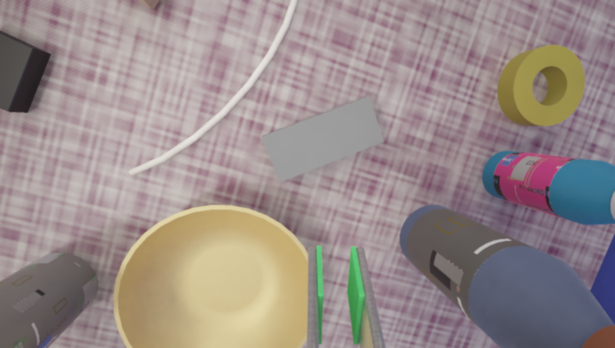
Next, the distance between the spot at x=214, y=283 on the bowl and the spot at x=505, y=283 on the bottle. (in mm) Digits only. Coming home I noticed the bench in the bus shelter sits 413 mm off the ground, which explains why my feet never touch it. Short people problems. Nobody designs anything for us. 211
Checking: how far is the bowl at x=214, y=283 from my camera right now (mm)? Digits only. 272
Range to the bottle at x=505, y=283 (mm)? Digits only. 172
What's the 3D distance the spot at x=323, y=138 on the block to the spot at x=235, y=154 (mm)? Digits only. 74
